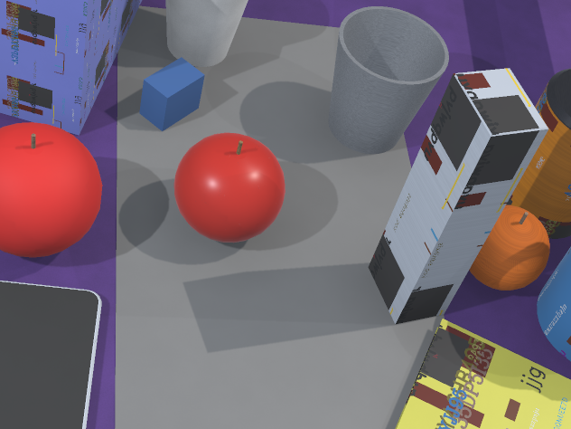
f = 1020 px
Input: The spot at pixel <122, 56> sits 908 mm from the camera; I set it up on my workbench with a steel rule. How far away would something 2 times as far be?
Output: Going by the figure you gave, it's 1816 mm.
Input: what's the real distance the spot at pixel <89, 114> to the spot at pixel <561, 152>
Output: 384 mm
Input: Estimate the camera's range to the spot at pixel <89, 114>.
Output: 857 mm from the camera.
